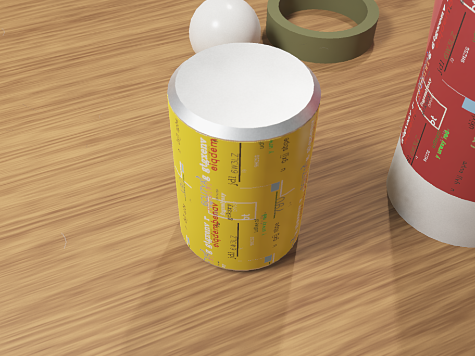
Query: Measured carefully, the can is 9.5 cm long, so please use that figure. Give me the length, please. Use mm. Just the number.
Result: 95
